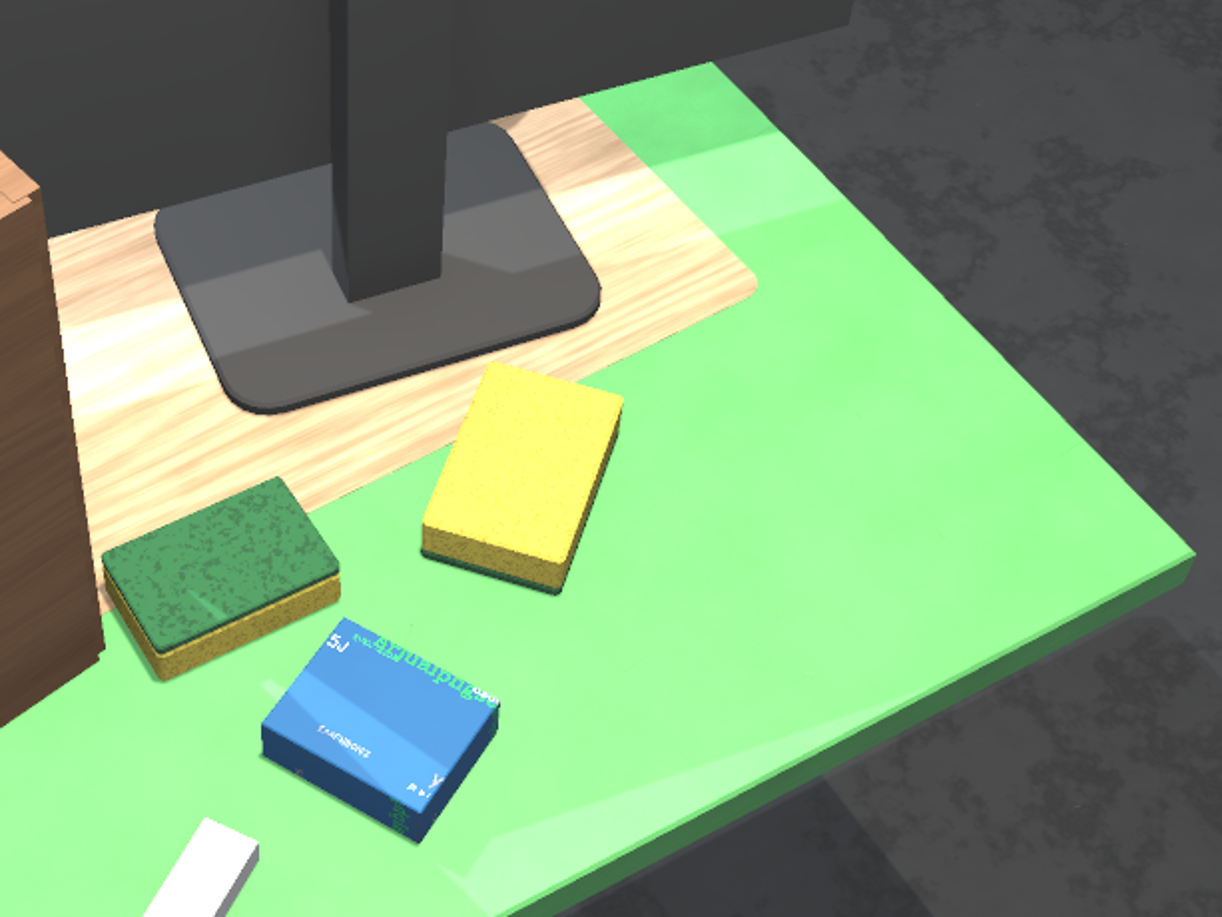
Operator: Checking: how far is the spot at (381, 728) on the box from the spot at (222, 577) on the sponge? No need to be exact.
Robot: They're about 11 centimeters apart.
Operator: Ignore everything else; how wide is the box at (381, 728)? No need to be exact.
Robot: Maybe 9 centimeters.
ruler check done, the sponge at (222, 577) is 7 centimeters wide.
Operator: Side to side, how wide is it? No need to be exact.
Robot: 7 centimeters wide.
